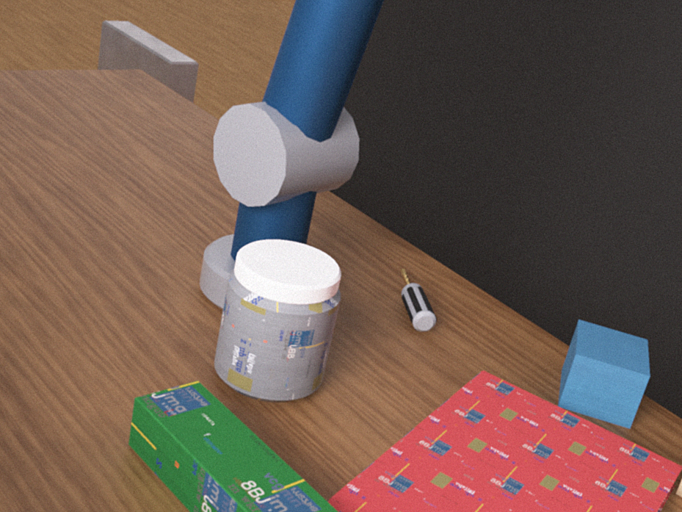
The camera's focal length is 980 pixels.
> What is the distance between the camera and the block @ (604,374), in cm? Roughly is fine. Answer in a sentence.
The block @ (604,374) is at a depth of 78cm.
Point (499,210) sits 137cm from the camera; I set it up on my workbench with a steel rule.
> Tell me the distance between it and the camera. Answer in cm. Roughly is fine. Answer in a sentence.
Measured from the camera, point (499,210) is 137cm away.
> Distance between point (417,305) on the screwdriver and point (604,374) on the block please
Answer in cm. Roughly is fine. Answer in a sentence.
The 3D distance between point (417,305) on the screwdriver and point (604,374) on the block comes to 18cm.
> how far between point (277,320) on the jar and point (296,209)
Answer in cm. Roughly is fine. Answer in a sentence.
The straight-line distance between point (277,320) on the jar and point (296,209) is 15cm.
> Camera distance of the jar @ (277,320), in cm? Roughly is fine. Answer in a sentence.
Relative to the camera, the jar @ (277,320) sits at a depth of 69cm.
